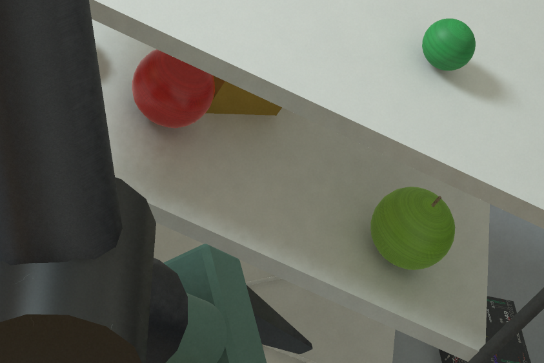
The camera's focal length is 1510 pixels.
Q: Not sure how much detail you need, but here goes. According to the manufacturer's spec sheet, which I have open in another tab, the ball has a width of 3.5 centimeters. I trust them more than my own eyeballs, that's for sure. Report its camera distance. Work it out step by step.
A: Physical size ≈ 3.5 cm (as stated)
Edge pixels: (422, 44), (475, 44)
Size in the image = 475 − 422 = 53 px
Distance from the camera = focal length × physical size ÷ size in the image = 1510 × 3.5 ÷ 53 = 99.7 cm
